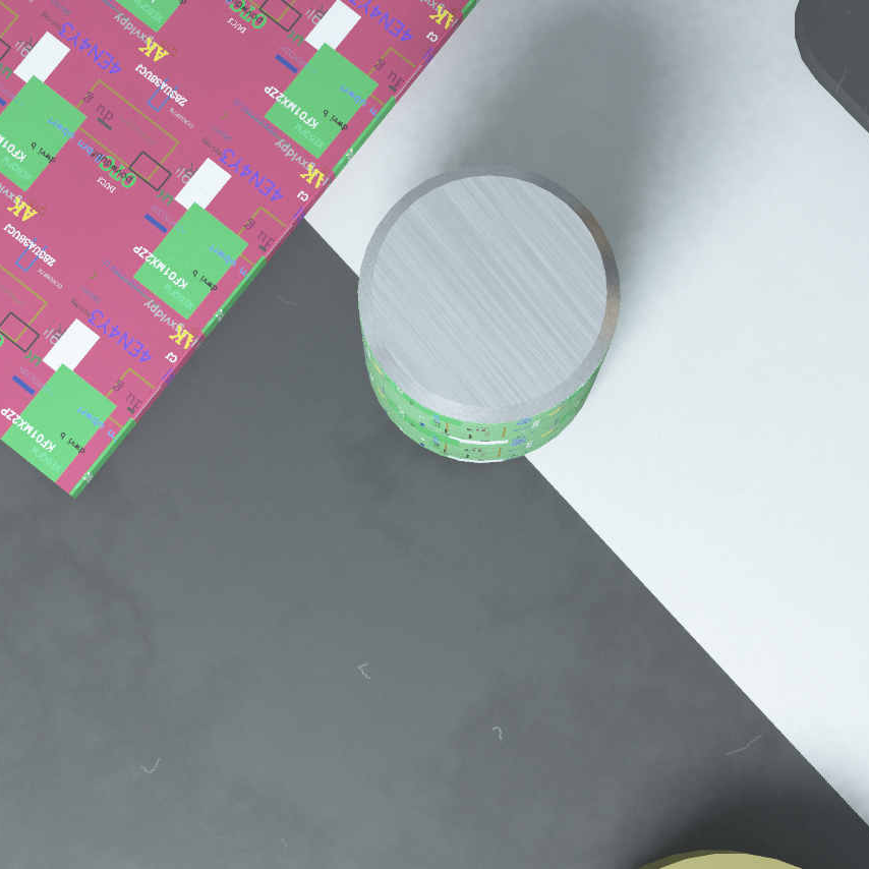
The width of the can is 7cm.
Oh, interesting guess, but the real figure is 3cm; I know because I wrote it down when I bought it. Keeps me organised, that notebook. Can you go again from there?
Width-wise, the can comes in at 3cm.
